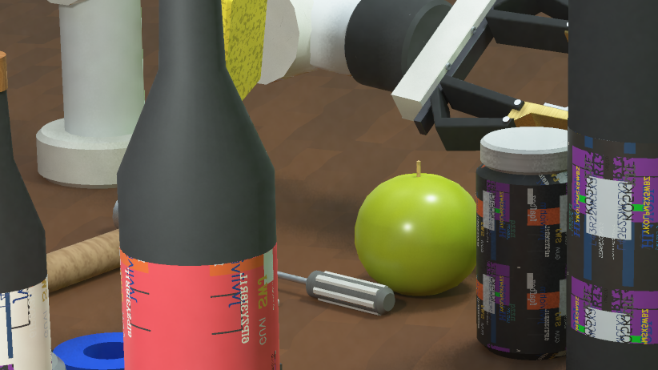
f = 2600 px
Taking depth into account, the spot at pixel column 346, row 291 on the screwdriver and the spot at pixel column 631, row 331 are 25 cm apart.
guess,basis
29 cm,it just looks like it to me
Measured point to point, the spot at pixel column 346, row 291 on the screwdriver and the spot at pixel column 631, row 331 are 25 cm apart.
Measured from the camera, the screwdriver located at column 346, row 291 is 164 cm away.
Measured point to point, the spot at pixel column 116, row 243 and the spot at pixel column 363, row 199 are 24 cm apart.
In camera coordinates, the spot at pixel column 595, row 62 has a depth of 142 cm.
